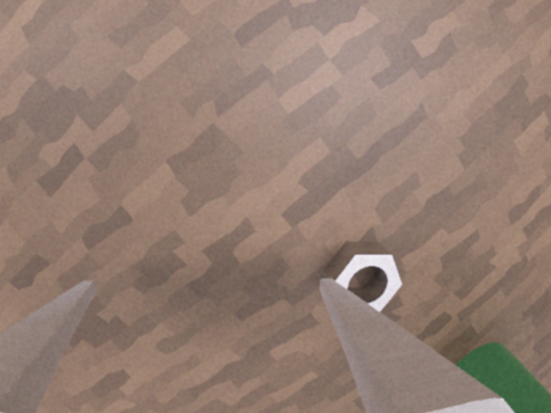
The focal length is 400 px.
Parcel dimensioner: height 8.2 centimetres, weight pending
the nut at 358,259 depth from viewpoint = 18 centimetres
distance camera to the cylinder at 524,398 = 18.1 centimetres
